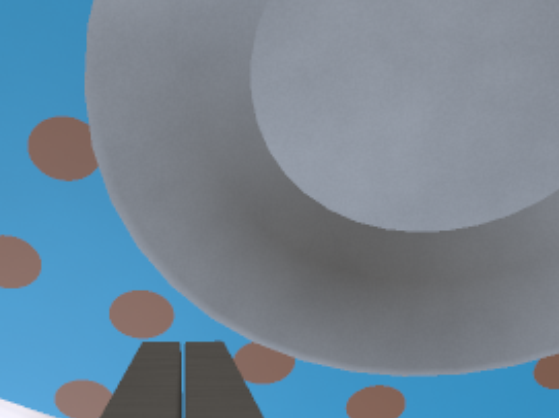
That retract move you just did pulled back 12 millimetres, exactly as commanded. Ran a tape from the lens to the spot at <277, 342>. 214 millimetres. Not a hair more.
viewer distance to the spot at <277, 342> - 214 millimetres
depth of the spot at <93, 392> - 250 millimetres
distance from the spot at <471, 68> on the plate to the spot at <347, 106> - 30 millimetres
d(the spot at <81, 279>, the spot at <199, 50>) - 83 millimetres
